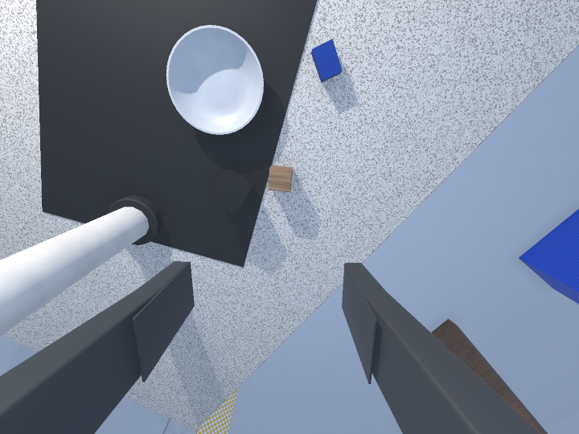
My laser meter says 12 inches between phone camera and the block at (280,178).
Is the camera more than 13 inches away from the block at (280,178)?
Nope
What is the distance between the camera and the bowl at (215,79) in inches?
12 inches
